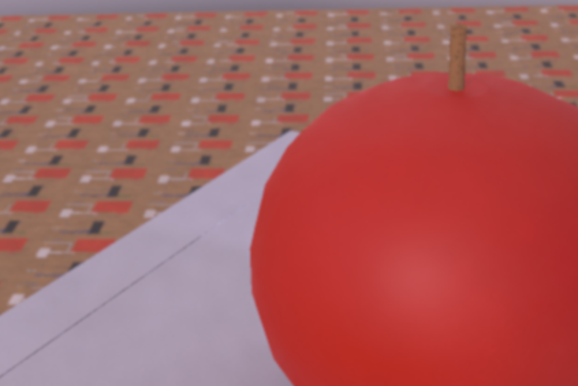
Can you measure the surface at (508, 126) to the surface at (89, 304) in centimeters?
Close to 11.1 cm.

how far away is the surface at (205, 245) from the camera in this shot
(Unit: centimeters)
Around 25.5 cm.

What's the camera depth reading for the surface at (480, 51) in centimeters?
Somewhere near 401.8 cm.

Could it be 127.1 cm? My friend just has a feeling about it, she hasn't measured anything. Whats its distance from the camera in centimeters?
Somewhere near 401.8 cm.

